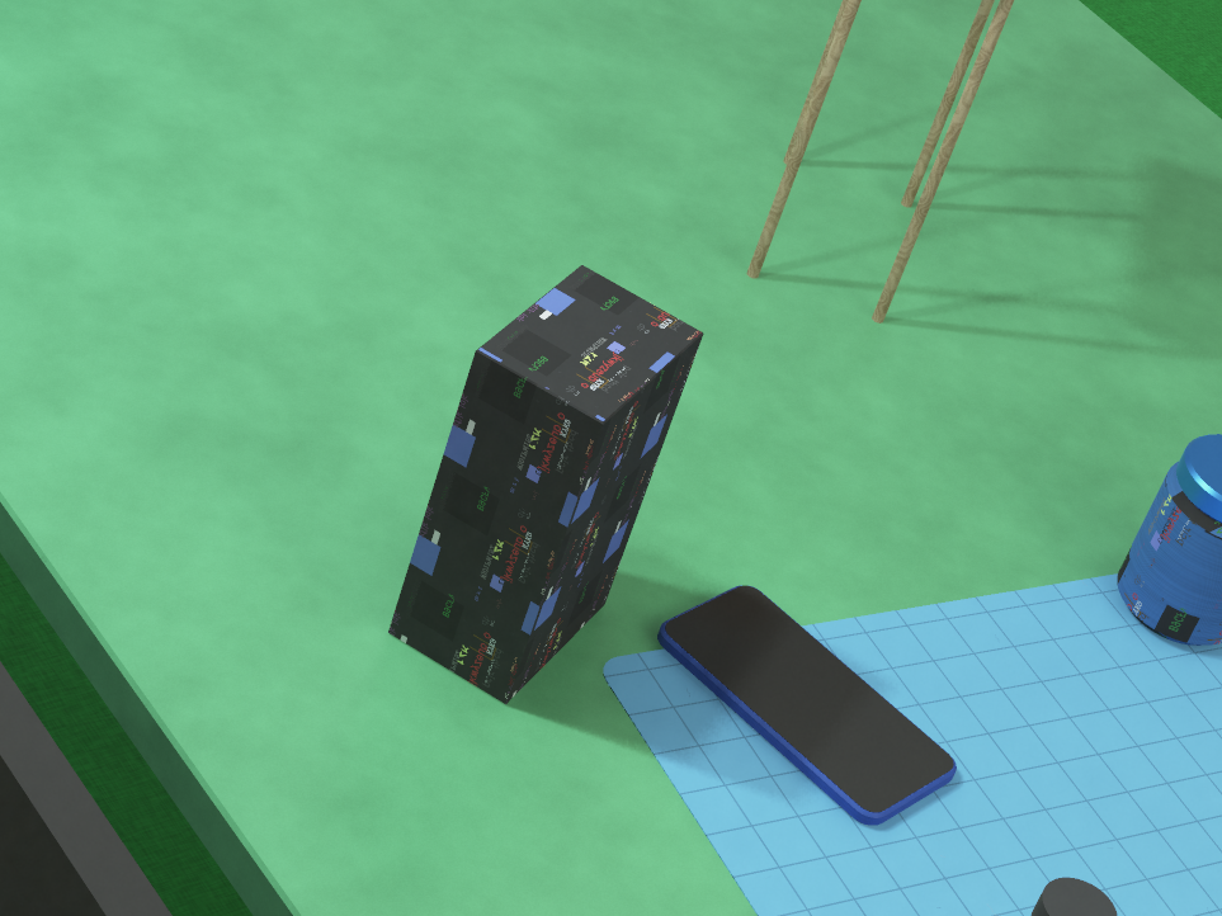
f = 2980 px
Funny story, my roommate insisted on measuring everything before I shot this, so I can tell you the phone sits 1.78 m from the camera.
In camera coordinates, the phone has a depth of 1.78 m.
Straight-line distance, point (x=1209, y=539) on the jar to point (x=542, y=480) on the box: 0.49 m.
